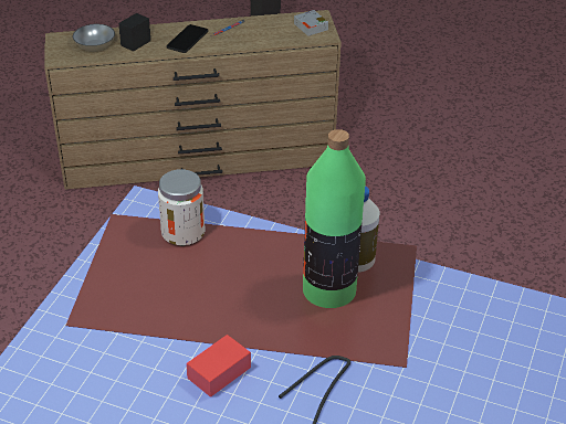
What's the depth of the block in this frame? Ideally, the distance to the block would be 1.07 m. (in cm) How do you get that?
True span: about 9.4 cm
Edge pixels: (193, 383), (244, 347)
Span in pixels = sqrt((244 - 193)^2 + (383 - 347)^2) = 62 px
Focal length: about 1050 px
Depth = focal length * true span / span in pixels = 1050 * 9.4 / 62 = 159.2 cm
